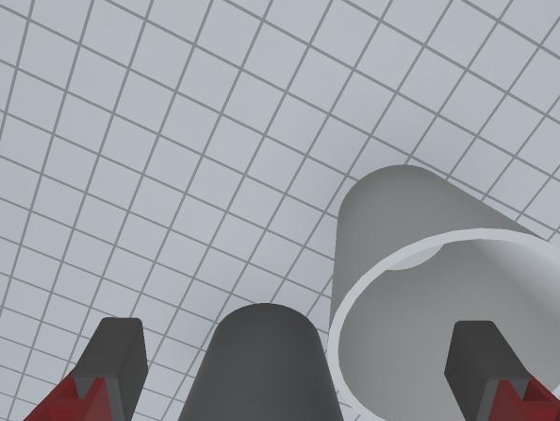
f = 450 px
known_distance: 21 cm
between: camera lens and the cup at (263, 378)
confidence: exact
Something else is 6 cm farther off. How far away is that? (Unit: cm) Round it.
27 cm
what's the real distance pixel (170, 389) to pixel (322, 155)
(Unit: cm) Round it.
19 cm
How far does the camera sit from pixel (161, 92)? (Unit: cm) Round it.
22 cm
